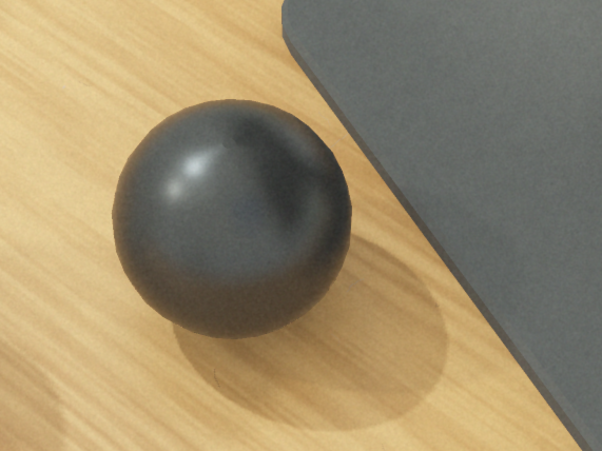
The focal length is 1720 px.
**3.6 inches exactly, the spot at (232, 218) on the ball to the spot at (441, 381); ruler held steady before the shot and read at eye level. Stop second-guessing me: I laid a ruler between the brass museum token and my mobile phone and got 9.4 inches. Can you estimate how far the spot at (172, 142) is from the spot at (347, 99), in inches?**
About 4 inches.

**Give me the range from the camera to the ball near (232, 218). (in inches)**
About 18.9 inches.

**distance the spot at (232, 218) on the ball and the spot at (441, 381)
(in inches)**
3.6 inches.

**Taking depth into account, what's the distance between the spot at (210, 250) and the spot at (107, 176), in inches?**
About 3.9 inches.

